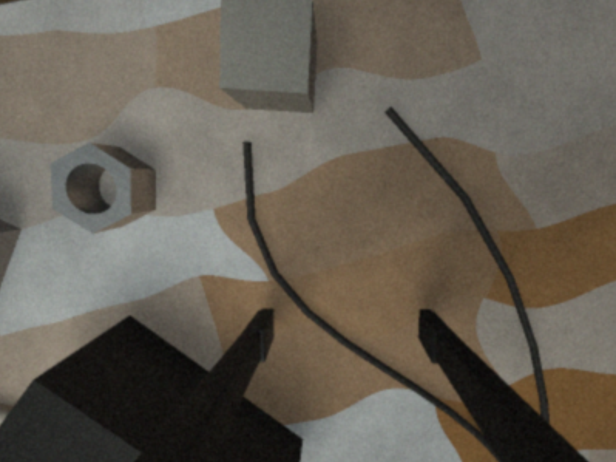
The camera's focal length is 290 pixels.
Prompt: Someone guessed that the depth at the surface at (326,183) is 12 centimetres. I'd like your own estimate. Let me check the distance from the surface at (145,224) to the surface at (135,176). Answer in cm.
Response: Around 3.3 centimetres

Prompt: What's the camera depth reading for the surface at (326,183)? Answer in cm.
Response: Around 15.8 centimetres

